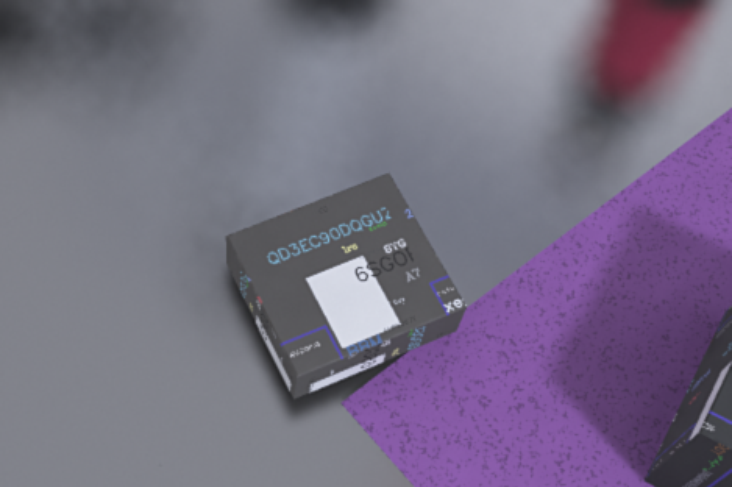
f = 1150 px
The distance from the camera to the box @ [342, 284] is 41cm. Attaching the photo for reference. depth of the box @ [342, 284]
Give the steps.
Depth = 41.0 cm (from the question)
There's nothing to calculate: the depth is 41.0 cm.
